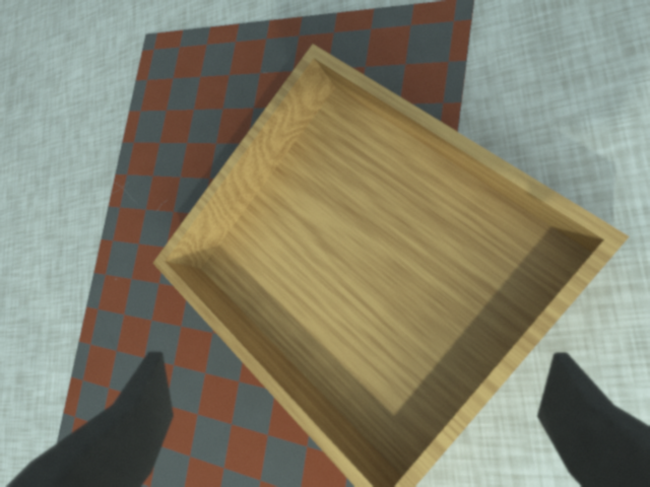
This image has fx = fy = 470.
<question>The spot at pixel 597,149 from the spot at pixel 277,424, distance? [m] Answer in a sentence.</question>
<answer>A straight line from the spot at pixel 597,149 to the spot at pixel 277,424 would be 0.232 m long.</answer>
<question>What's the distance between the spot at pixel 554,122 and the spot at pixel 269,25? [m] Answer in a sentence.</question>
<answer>Measured point to point, the spot at pixel 554,122 and the spot at pixel 269,25 are 0.202 m apart.</answer>
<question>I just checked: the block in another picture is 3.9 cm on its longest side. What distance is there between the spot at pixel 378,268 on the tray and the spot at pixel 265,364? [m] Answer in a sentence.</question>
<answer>Taking depth into account, the spot at pixel 378,268 on the tray and the spot at pixel 265,364 are 0.082 m apart.</answer>
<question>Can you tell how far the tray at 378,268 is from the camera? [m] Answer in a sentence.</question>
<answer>The tray at 378,268 has a depth from the camera of 0.266 m.</answer>
